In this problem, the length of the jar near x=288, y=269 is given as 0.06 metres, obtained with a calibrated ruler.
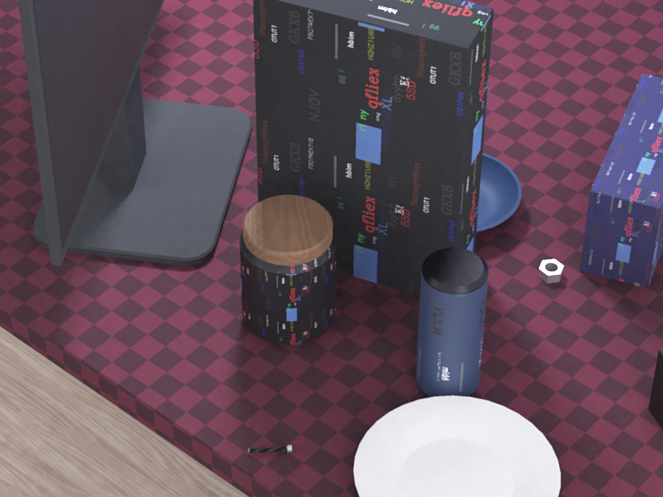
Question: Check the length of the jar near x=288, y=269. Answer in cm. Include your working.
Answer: Physical span: about 6.0 cm, as given
So the length is 6.0 cm.
